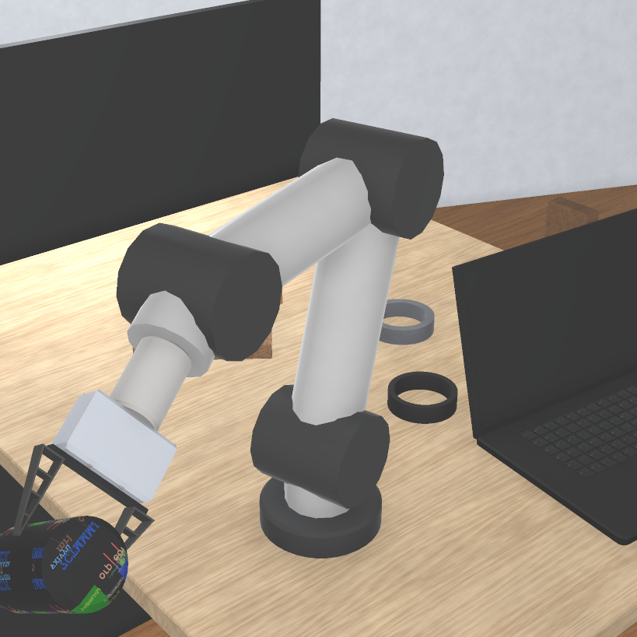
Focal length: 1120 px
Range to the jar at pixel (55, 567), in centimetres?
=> The camera is 82.3 centimeters from the jar at pixel (55, 567).
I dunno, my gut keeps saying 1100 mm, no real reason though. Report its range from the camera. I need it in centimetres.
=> About 82.3 centimeters.
